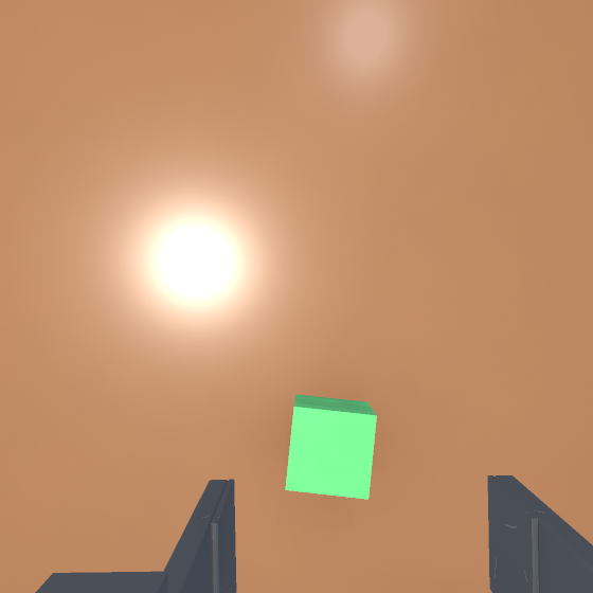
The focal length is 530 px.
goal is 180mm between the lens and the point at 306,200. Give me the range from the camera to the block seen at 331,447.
189mm
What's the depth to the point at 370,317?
220mm
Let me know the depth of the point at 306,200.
222mm
